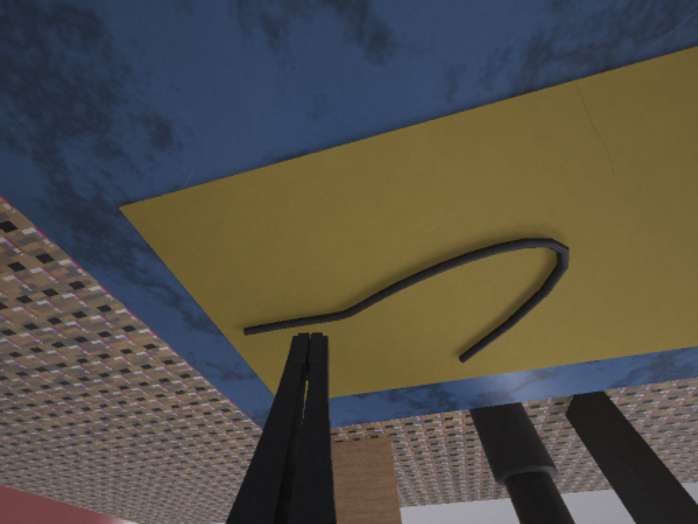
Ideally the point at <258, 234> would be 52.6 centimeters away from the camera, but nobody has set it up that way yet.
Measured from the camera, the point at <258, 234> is 16.2 centimeters away.
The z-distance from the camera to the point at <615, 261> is 17.7 centimeters.
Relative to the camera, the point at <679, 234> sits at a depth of 16.5 centimeters.
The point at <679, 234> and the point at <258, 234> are 27.1 centimeters apart.
